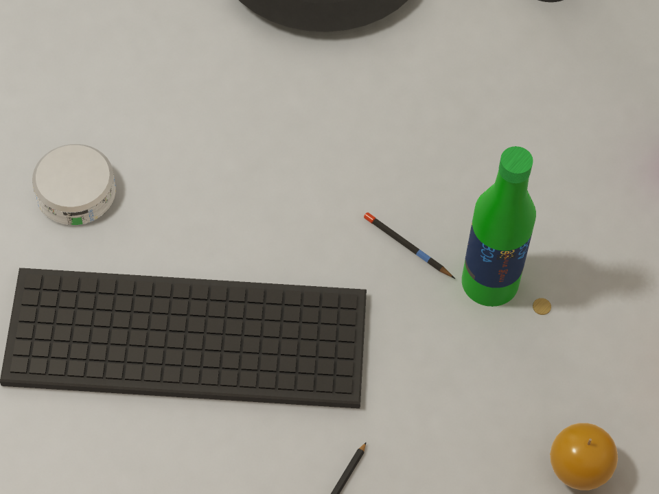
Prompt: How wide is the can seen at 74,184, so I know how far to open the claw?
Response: I'd estimate 0.3 ft.

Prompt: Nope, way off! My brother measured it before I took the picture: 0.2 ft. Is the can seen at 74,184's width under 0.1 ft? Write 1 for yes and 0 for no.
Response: 0

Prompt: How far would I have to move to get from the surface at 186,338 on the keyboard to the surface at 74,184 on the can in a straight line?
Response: 0.5 ft

